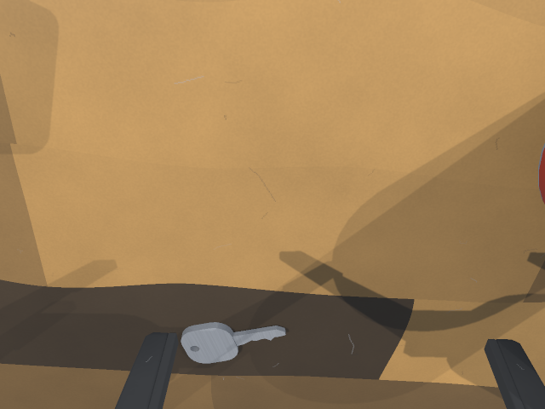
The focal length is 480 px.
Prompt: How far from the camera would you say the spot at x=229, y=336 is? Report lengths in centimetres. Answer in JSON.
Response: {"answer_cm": 20}

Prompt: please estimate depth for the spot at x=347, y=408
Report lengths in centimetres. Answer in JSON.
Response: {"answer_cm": 23.7}

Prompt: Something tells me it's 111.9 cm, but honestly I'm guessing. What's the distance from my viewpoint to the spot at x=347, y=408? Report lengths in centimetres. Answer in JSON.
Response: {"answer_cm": 23.7}

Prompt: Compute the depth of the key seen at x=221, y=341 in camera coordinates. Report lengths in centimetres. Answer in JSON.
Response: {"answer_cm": 20.2}

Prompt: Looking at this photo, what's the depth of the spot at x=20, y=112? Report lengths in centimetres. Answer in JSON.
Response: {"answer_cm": 14.5}

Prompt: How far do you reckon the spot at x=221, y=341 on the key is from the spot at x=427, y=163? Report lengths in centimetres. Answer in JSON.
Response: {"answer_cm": 11.2}

